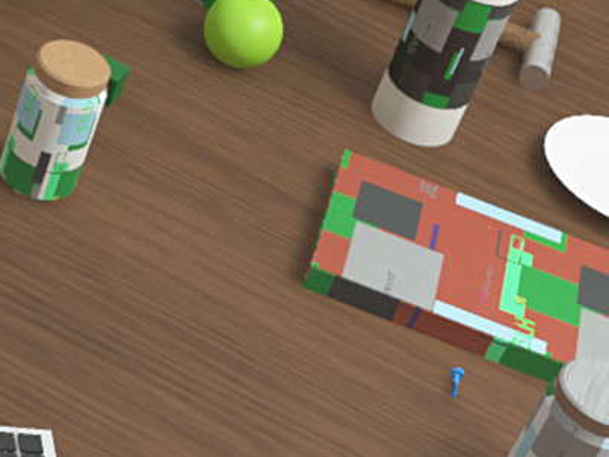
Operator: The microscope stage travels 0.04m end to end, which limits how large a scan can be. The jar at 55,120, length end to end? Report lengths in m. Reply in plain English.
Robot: Maybe 0.12m.
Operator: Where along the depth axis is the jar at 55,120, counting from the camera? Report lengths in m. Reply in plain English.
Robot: Maybe 1.64m.
